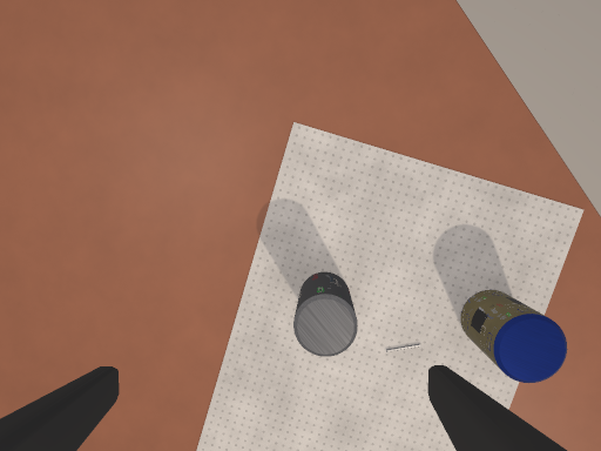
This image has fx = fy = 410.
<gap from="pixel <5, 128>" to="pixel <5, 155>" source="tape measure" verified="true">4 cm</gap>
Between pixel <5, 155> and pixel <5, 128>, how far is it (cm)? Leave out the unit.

4

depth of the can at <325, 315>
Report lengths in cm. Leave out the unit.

46.4

